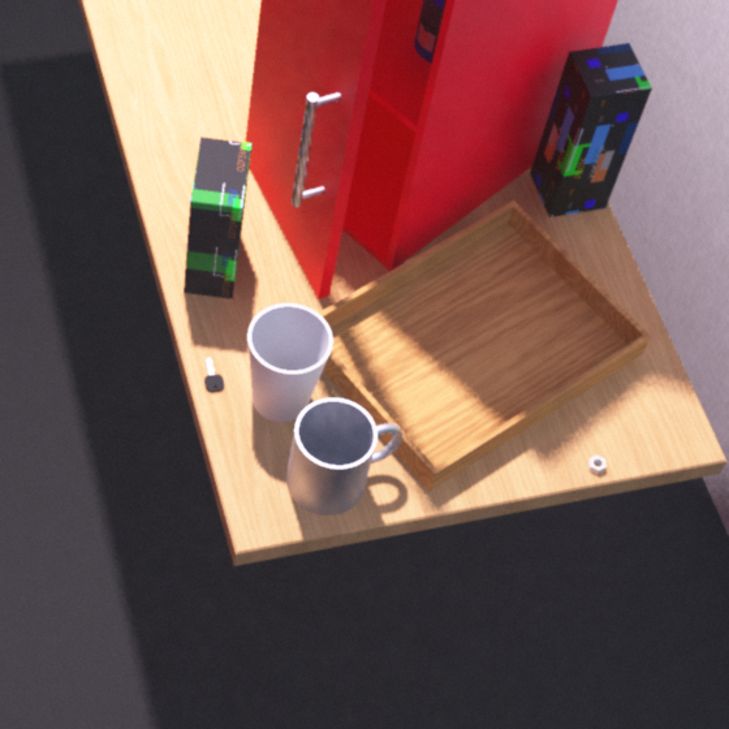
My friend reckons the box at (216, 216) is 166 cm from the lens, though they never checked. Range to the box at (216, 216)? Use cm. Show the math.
True span ≈ 5.8 cm
Edge pixels: (188, 214), (243, 221)
Span in pixels = √((243 − 188)² + (221 − 214)²) = 55 px
Focal length ≈ 1770 px
Distance from the camera = focal length × true span ÷ span in pixels = 1770 × 5.8 ÷ 55 = 186.7 cm
